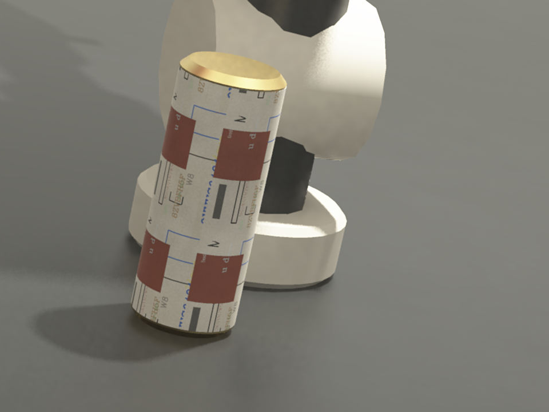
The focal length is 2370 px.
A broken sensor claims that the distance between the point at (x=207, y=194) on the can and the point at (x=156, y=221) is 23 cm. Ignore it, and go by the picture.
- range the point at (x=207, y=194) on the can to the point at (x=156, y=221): 3.3 cm
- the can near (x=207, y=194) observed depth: 113.9 cm
